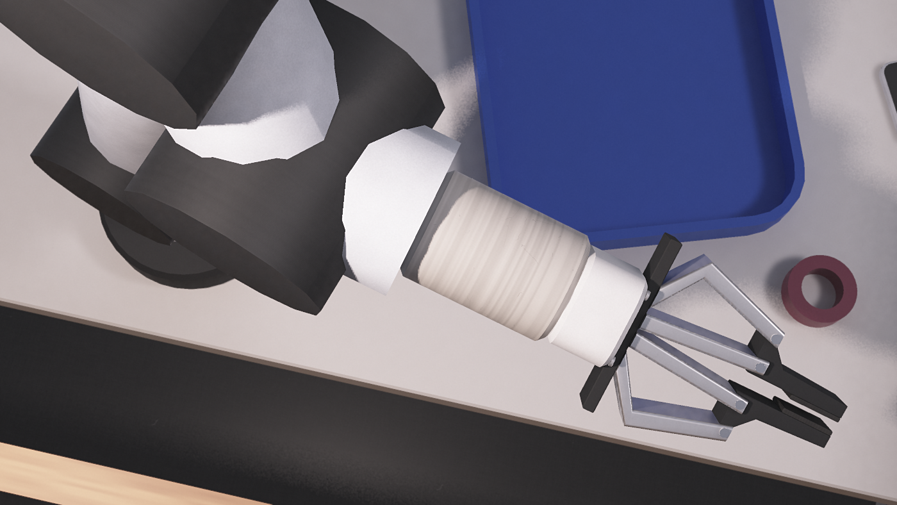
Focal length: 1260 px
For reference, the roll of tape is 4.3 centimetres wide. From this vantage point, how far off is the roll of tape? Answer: The depth is 72.8 centimetres.
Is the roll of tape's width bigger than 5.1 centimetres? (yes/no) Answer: no
